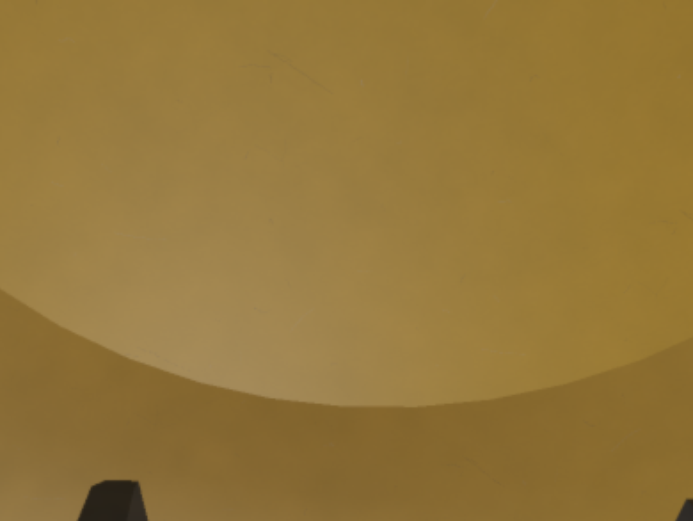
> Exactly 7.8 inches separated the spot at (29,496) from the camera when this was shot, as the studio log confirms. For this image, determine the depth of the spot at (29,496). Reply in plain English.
The scene depth at the spot at (29,496) is 7.8 inches.
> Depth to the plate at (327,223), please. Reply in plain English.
The z-distance from the camera to the plate at (327,223) is 6.2 inches.
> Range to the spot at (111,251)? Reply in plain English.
The spot at (111,251) is at a depth of 6.4 inches.
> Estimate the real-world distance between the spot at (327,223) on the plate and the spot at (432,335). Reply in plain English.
Measured point to point, the spot at (327,223) on the plate and the spot at (432,335) are 1.4 inches apart.
